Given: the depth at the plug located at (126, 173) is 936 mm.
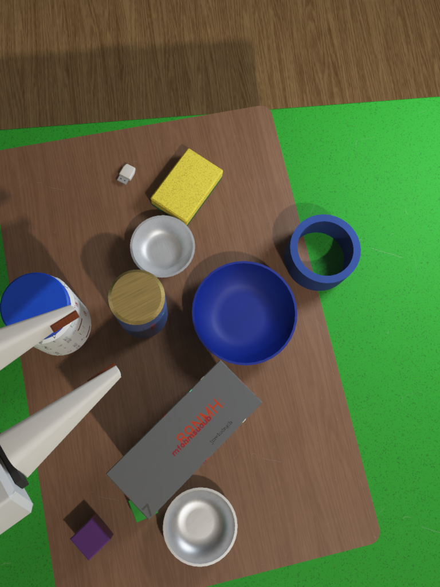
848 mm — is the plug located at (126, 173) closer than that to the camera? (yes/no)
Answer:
No.
